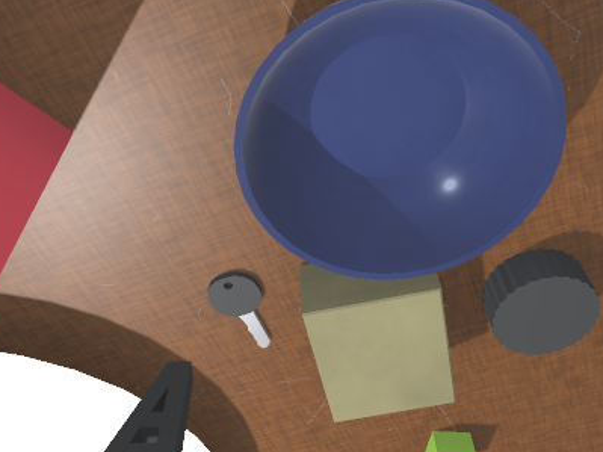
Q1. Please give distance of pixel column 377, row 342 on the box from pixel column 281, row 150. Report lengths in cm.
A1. 8.9 cm

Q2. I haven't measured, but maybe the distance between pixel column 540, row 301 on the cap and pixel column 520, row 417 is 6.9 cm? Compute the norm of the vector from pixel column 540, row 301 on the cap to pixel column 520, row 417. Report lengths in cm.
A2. 10.2 cm

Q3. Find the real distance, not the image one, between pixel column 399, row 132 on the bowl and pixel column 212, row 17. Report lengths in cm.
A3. 7.8 cm

